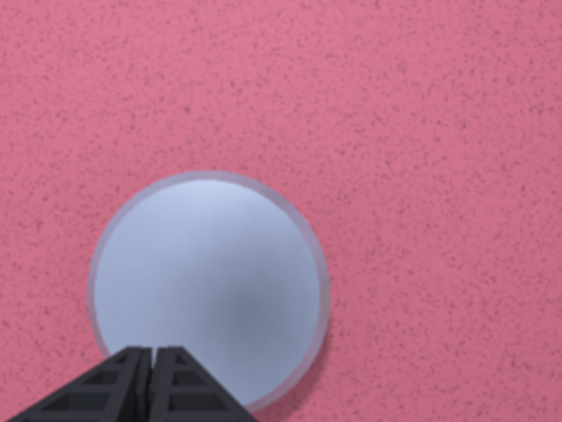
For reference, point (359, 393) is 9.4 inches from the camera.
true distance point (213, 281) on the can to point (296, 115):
3.1 inches
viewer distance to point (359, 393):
9.4 inches
